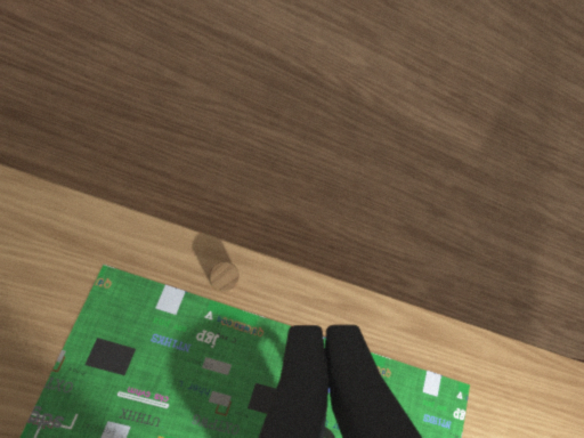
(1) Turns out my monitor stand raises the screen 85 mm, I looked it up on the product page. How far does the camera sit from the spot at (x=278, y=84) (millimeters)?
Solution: 1269 mm
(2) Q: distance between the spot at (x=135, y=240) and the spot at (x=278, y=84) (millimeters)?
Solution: 1035 mm
